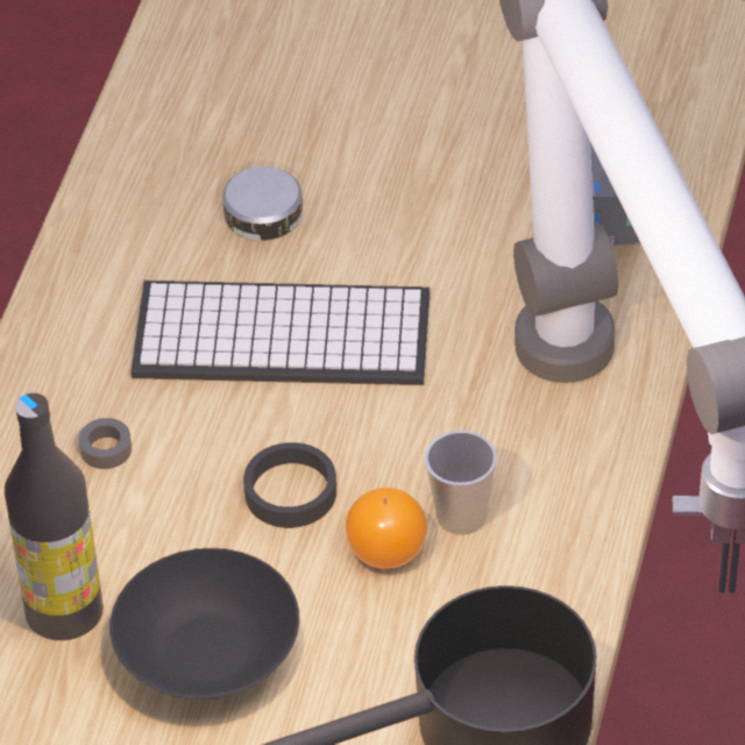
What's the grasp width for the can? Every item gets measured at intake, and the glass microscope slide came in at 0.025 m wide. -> 0.08 m
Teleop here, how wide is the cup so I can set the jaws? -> 0.06 m
